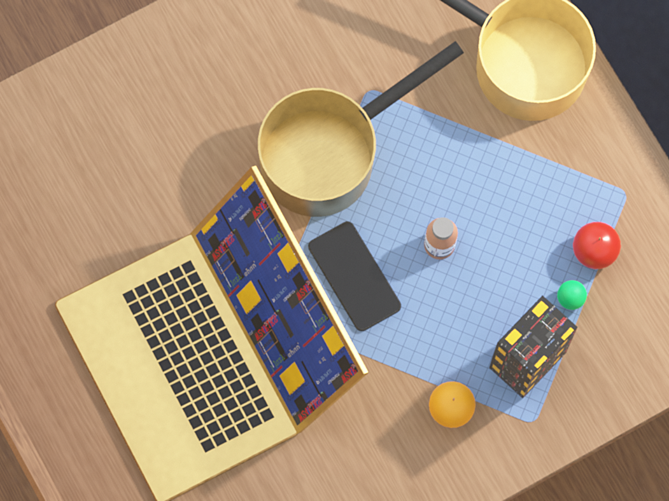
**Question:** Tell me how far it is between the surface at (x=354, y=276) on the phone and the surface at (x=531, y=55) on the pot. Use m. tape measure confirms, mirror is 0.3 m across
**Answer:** 0.4

